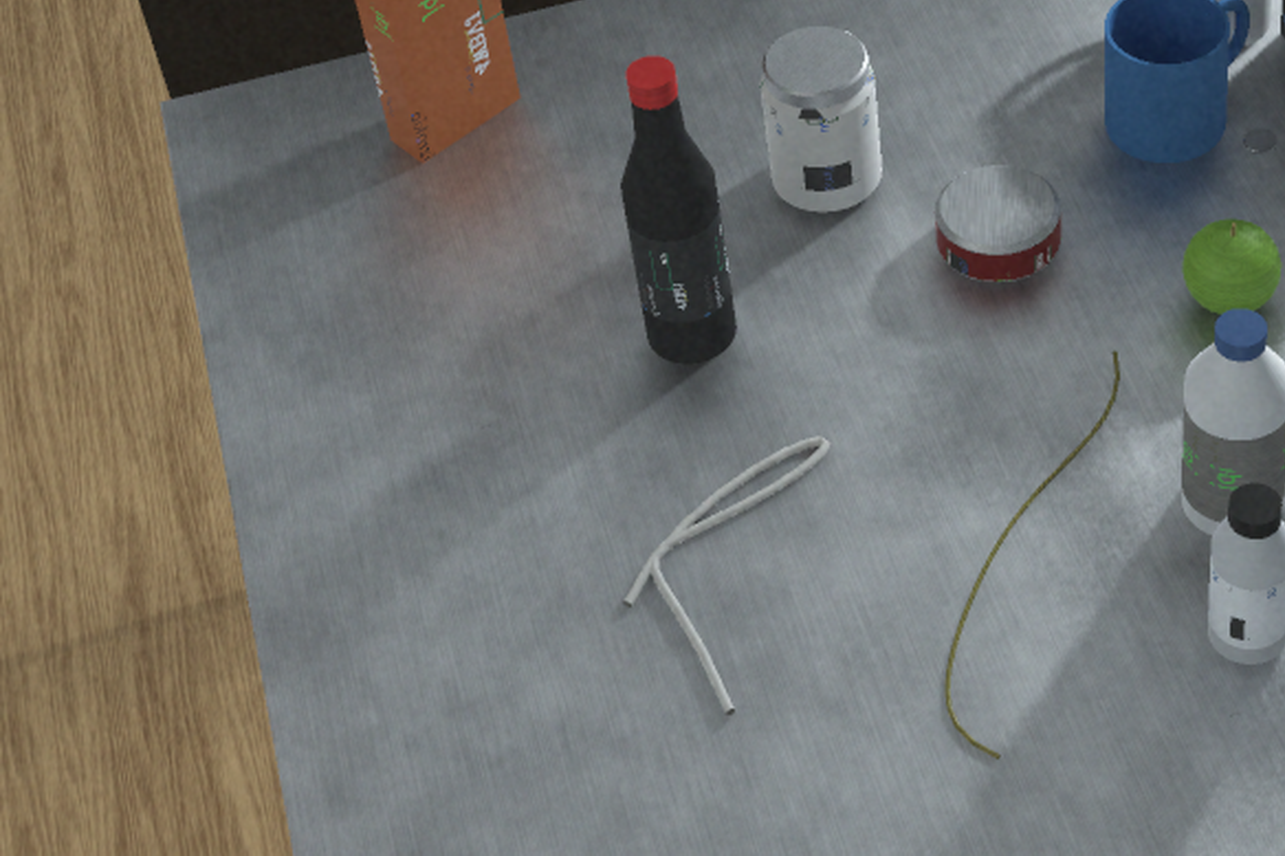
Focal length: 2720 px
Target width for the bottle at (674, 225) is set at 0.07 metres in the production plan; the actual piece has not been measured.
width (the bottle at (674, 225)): 0.06 metres
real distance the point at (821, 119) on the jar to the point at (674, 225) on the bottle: 0.16 metres
